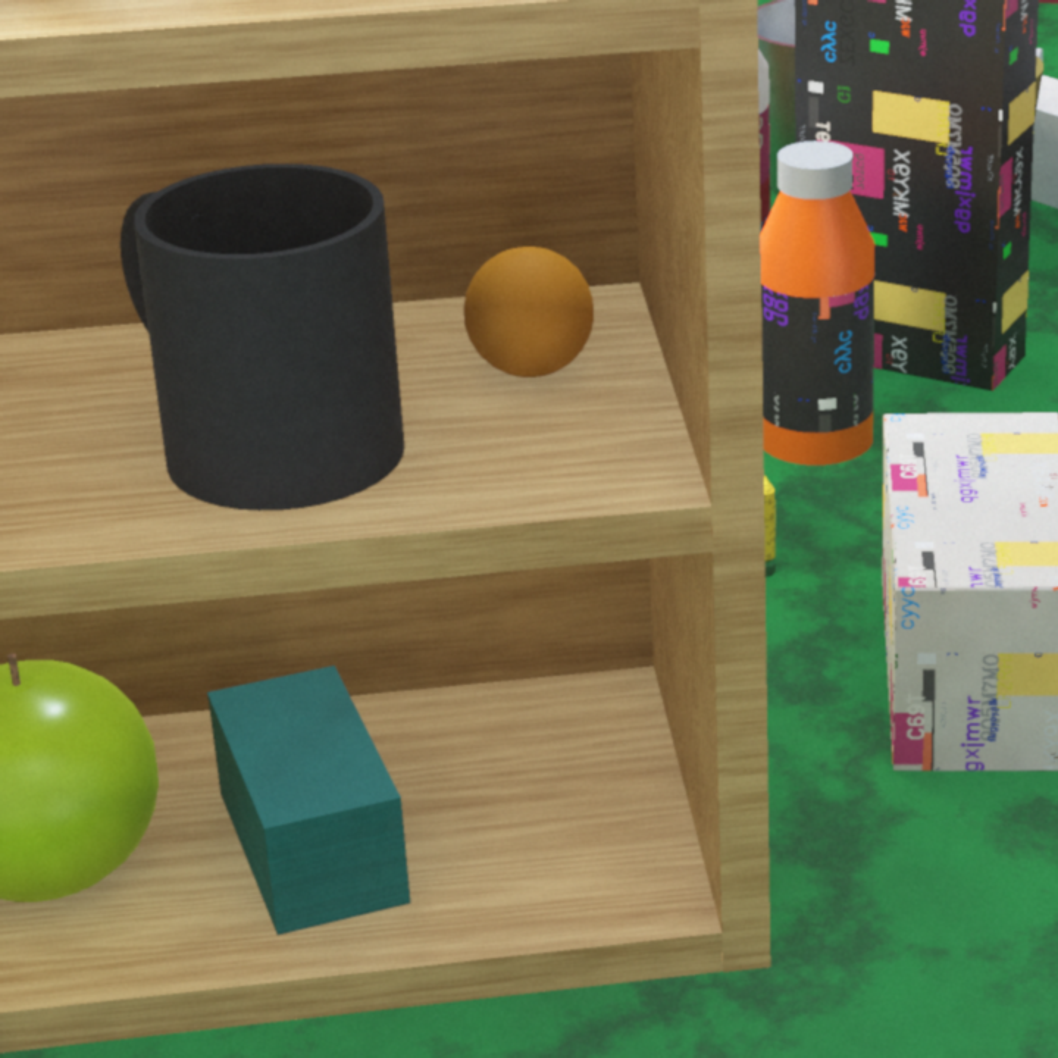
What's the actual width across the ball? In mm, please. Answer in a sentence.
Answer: I'd estimate 38 mm.
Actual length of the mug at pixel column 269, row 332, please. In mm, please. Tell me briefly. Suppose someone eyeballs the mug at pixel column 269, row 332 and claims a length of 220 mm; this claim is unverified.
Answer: Somewhere around 103 mm.
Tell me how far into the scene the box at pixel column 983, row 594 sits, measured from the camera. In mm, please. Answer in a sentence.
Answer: Its depth is about 907 mm.
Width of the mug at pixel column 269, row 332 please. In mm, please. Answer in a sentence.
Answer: I'd estimate 68 mm.
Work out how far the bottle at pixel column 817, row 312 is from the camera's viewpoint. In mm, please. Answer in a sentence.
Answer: It's about 1108 mm away.
